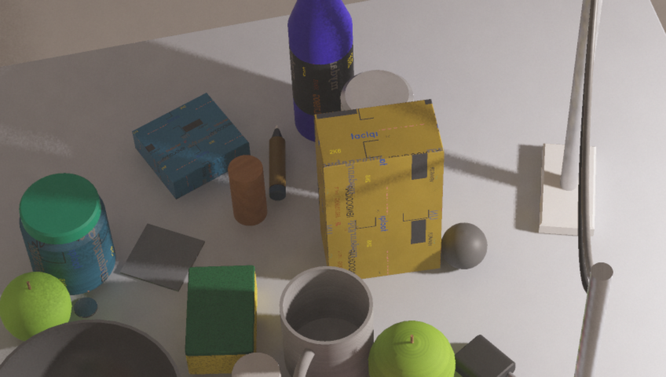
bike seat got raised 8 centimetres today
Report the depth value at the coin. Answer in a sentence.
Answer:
The range from the camera to the coin is 154 centimetres.
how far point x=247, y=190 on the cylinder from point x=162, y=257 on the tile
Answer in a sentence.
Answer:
A straight line from point x=247, y=190 on the cylinder to point x=162, y=257 on the tile would be 10 centimetres long.
